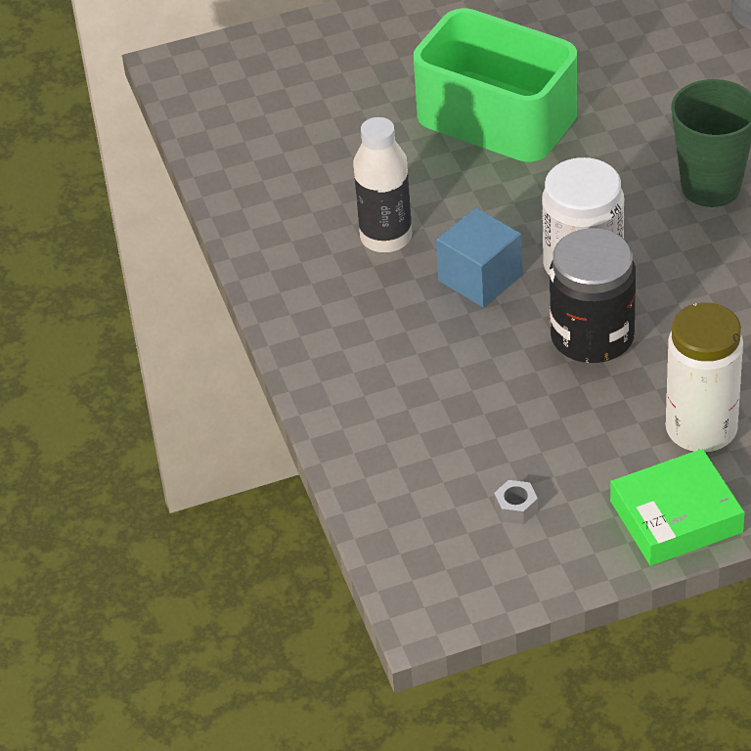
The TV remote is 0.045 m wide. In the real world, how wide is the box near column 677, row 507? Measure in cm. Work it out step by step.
Depth ≈ 213.3 cm
Opposite edges: (626, 524), (727, 488)
Size in pixels = √((727 - 626)² + (524 - 488)²) = 107 px
Focal length ≈ 2570 px
Physical size = depth · size in pixels / focal length = 213.3 · 107 / 2570 = 8.9 cm
